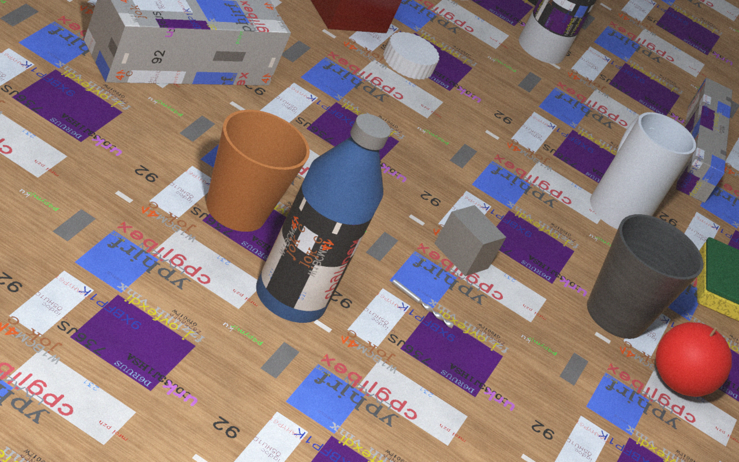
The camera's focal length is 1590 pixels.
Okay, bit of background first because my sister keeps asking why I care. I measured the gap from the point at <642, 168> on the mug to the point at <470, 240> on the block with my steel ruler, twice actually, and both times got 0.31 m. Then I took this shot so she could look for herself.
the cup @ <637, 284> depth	1.93 m
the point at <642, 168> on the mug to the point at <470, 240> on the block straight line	0.31 m
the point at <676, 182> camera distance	2.34 m
